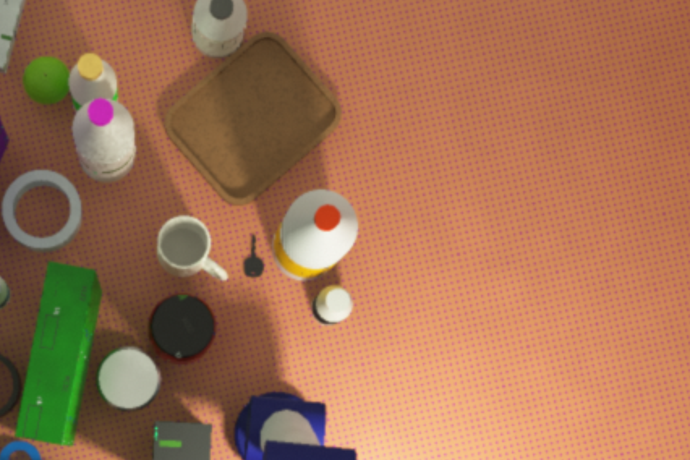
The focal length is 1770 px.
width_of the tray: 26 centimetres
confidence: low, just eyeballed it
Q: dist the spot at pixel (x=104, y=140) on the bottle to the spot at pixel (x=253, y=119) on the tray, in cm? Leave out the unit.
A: 30
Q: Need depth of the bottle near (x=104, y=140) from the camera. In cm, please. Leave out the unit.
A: 214
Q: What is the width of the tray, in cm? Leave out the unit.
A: 20
